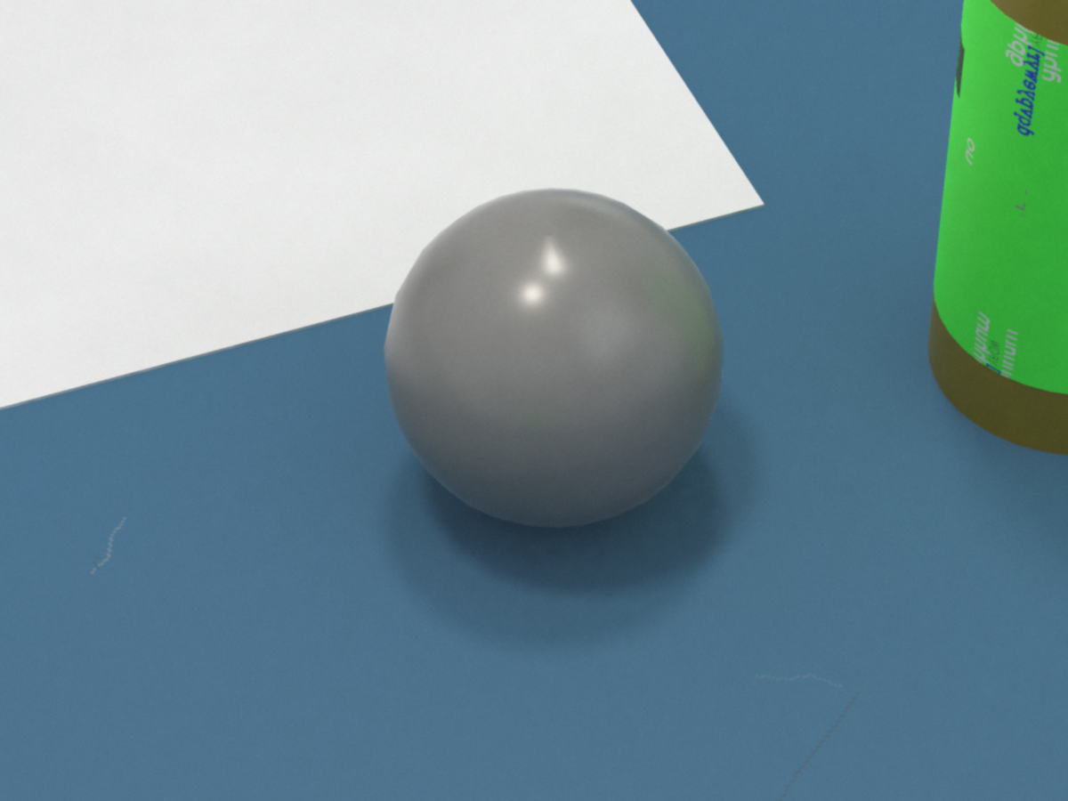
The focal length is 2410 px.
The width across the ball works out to 5.5 cm.
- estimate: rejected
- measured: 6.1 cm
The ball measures 6.1 cm across.
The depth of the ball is 41.4 cm.
